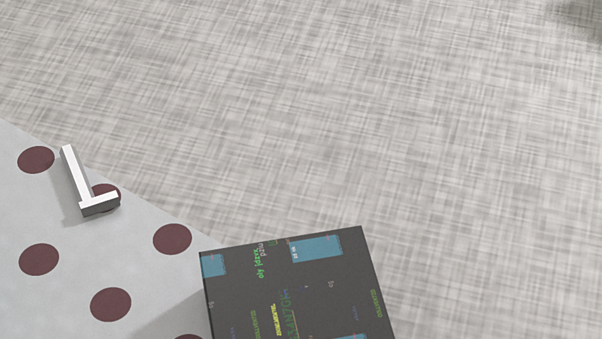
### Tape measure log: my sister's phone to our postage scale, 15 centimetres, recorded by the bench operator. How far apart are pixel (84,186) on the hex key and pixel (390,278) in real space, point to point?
Approximately 15 centimetres.

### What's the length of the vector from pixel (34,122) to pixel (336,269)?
Approximately 19 centimetres.

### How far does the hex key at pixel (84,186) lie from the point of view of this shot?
Approximately 48 centimetres.

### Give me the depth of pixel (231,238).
Approximately 47 centimetres.

